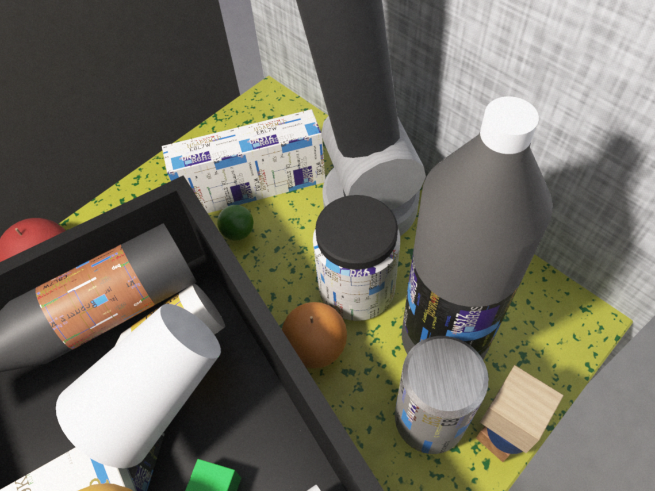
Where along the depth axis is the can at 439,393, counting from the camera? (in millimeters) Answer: 440 millimeters
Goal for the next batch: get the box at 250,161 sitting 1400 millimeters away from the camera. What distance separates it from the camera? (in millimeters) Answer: 640 millimeters
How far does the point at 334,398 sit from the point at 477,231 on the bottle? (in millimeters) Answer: 266 millimeters
